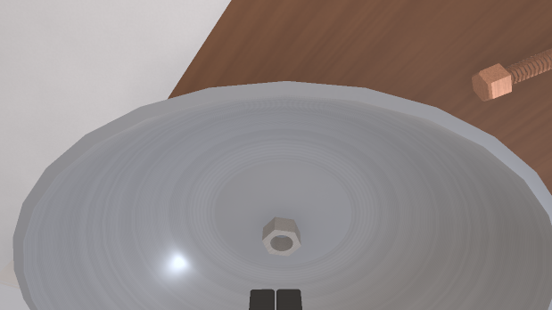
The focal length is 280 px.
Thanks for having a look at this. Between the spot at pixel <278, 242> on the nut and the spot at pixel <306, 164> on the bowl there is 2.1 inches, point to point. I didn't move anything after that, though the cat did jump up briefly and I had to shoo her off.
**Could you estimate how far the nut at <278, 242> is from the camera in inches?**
6.3 inches from the camera.

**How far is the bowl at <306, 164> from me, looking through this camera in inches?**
Depth: 5.5 inches.

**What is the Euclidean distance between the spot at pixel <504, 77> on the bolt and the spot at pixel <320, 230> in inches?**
It comes to 4.3 inches.

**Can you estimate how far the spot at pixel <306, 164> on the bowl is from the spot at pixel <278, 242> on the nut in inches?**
It comes to 2.1 inches.

